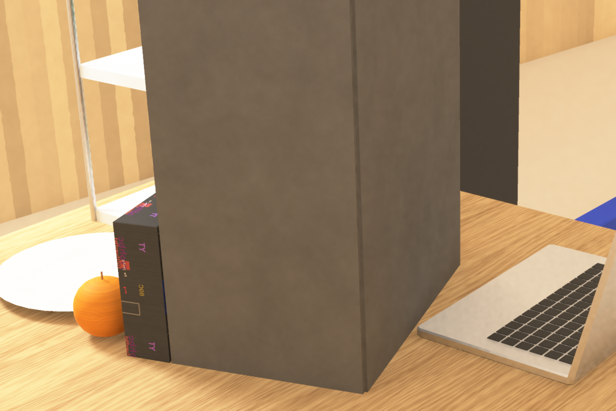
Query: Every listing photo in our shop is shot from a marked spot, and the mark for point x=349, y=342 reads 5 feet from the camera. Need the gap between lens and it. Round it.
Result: 5 feet.
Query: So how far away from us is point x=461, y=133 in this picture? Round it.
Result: 12 feet.
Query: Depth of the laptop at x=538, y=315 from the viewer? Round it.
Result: 6 feet.
